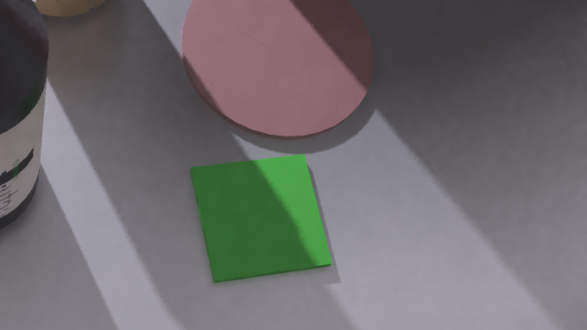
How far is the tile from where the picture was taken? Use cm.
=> About 51.4 centimetres.
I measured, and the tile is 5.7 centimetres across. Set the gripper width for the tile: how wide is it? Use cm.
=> 5.7 centimetres.
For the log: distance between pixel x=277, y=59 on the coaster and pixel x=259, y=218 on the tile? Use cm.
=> About 8.8 centimetres.
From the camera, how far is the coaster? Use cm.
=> About 55.1 centimetres.
